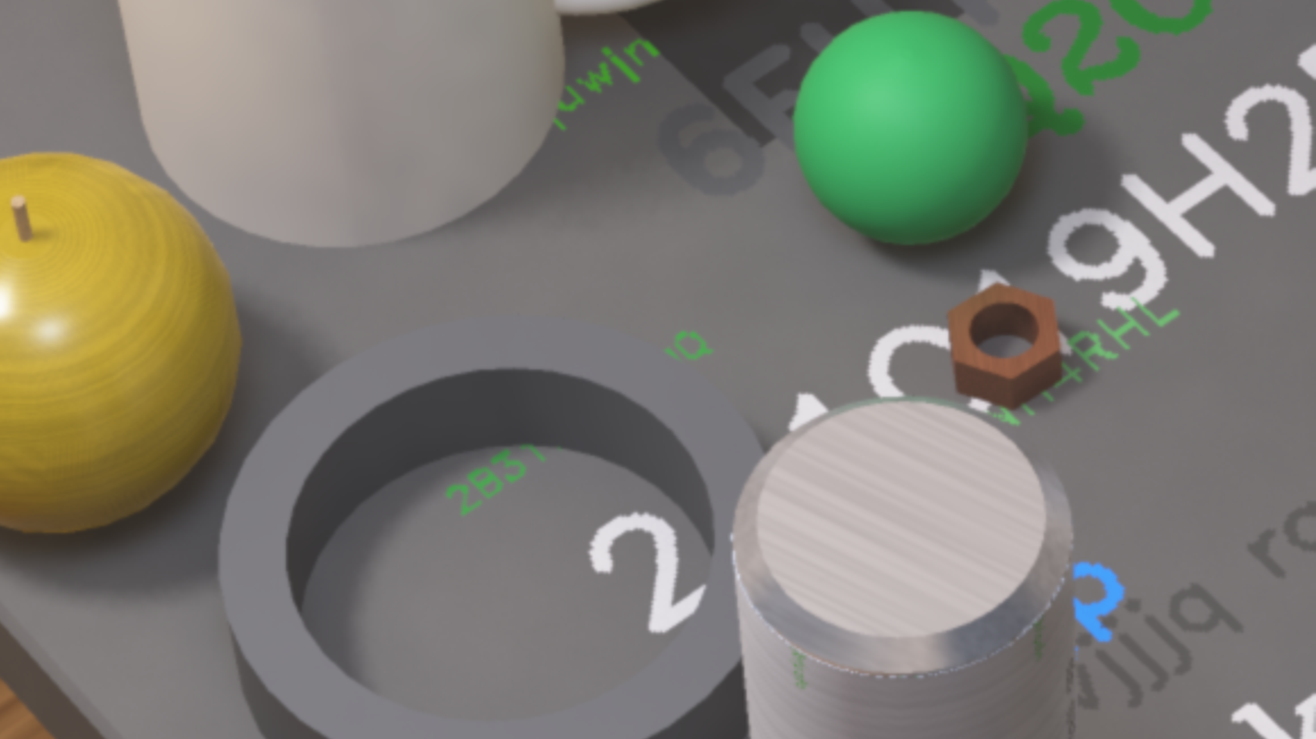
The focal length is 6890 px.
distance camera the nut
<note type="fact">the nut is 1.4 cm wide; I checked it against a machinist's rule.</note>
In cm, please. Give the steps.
Physical span ≈ 1.4 cm, as given
Endpoints: (952, 353), (1058, 338)
Apparent span = √((1058 - 952)² + (353 - 338)²) = 107 px
Depth = focal length · physical span / apparent span = 6890 · 1.4 / 107 = 90.1 cm
